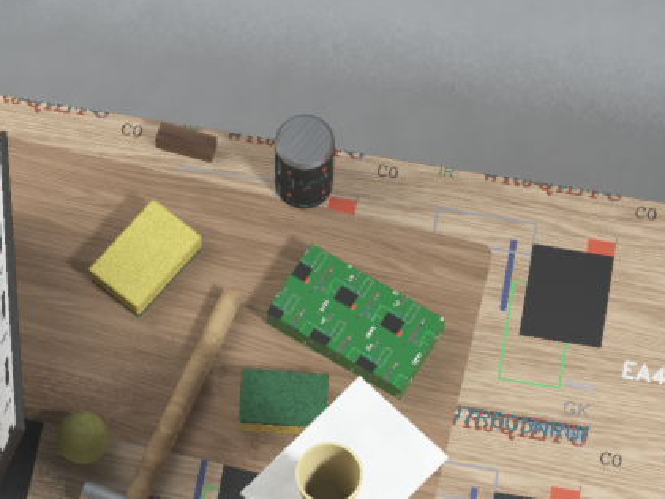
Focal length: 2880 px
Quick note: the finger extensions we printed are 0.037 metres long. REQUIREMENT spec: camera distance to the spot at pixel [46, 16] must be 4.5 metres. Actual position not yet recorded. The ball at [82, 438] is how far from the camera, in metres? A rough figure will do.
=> 3.1 metres.
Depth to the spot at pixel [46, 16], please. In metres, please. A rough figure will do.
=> 4.1 metres.
